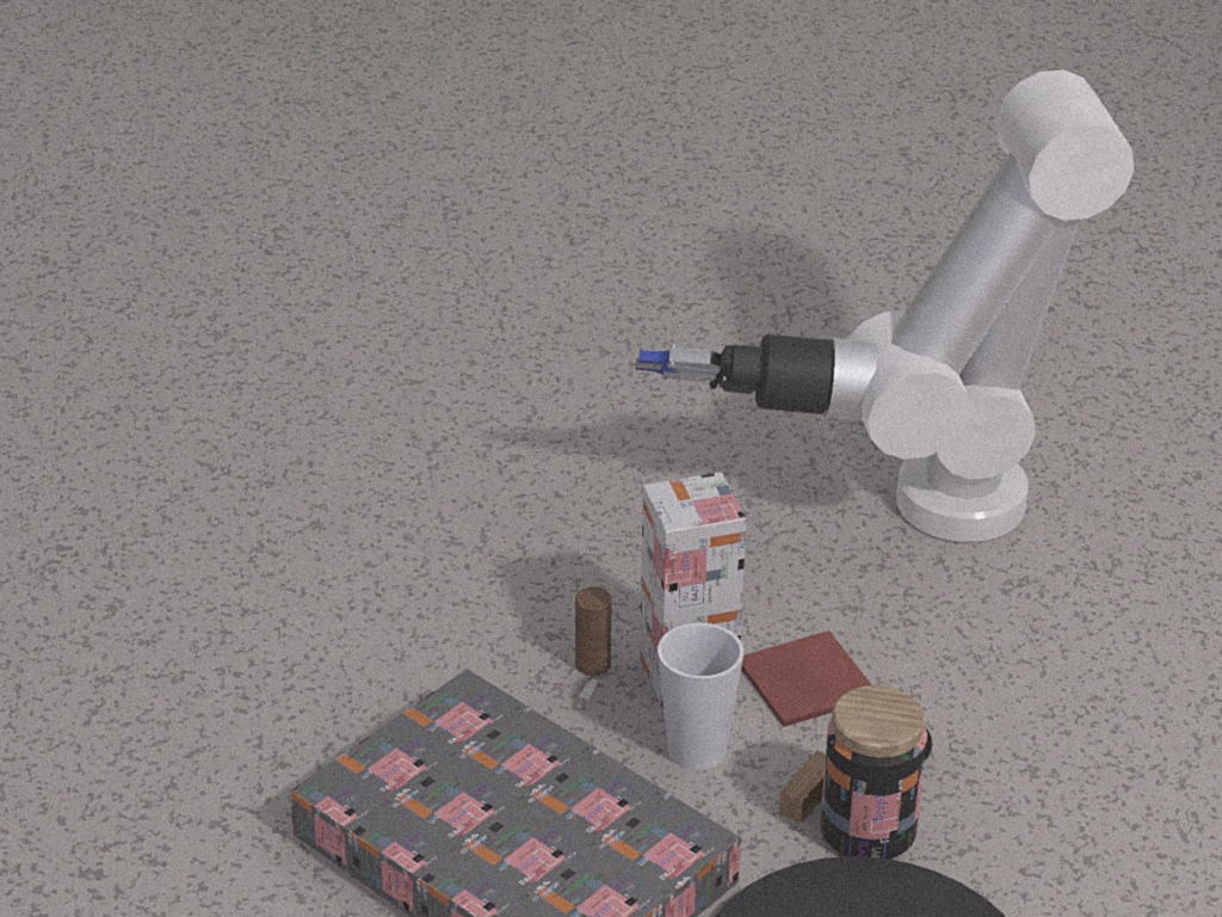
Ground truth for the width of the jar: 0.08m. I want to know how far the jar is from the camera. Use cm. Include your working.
Real size ~ 8.0 cm (given)
Endpoints: (825, 767), (922, 775)
Size in the image = sqrt((922 - 825)**2 + (775 - 767)**2) = 97 px
Focal length ~ 2650 px
Depth = focal length * real size / size in the image = 2650 * 8.0 / 97 = 218.6 cm
